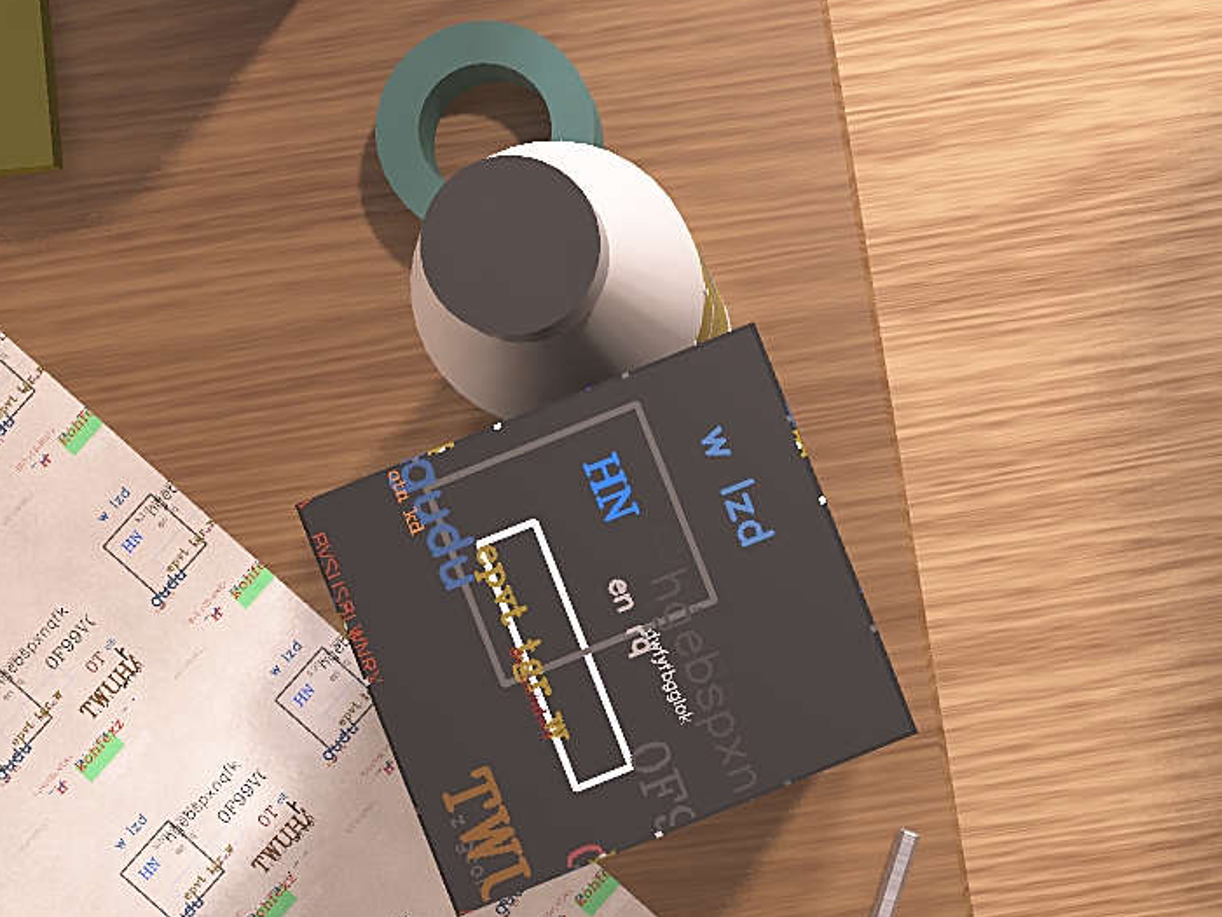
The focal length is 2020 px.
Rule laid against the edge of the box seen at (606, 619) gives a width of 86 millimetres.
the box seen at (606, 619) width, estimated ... 86 millimetres
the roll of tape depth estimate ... 563 millimetres
